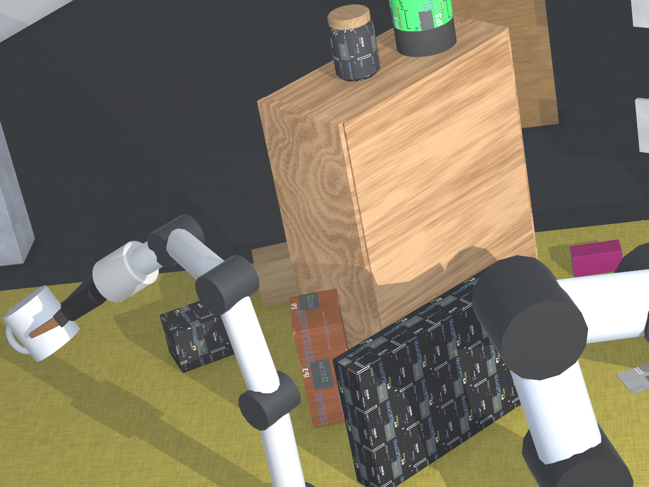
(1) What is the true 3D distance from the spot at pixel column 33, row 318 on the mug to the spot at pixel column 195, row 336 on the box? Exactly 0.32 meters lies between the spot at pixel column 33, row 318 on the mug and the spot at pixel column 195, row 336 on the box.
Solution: 0.32 meters.
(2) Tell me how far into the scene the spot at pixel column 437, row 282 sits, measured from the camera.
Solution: 3.08 meters.
